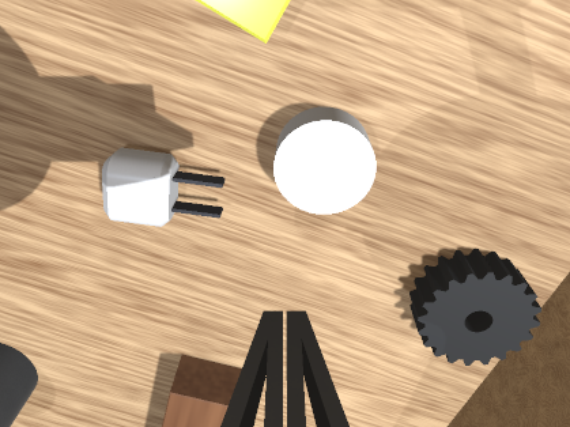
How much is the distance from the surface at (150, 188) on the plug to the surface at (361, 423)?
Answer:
Around 16.5 centimeters, point to point.
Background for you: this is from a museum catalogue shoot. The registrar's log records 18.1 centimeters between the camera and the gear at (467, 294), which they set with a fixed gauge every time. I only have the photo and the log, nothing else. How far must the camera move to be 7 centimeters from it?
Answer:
It works out to 11.1 centimeters.
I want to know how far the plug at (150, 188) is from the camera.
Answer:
It's 16.1 centimeters away.
